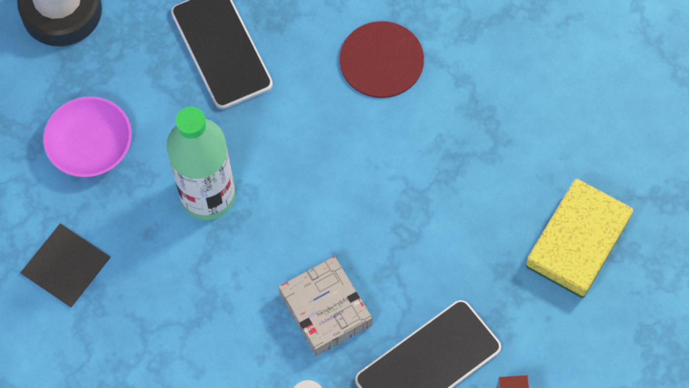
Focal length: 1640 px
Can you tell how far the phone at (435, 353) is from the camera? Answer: 5.8 ft
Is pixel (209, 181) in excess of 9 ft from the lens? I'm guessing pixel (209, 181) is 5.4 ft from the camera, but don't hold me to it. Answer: no
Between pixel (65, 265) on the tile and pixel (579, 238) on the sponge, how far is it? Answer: 1.9 ft
